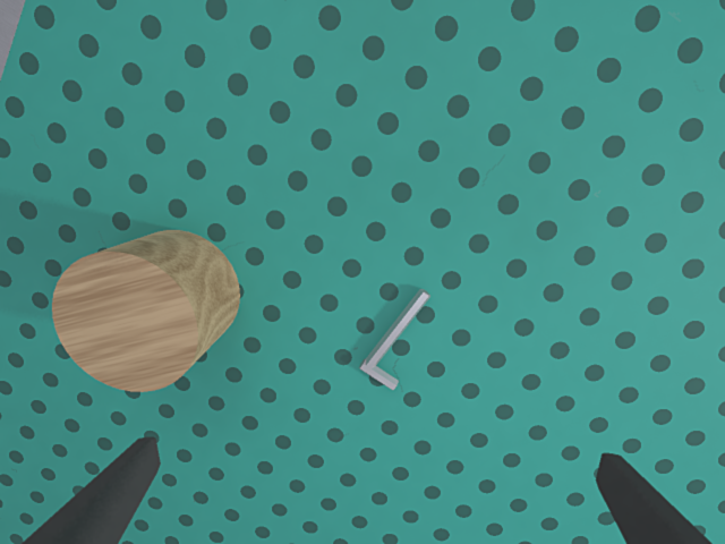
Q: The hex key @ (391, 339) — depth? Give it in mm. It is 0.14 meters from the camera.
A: 140 millimetres
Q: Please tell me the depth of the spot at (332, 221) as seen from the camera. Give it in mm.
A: ~134 millimetres
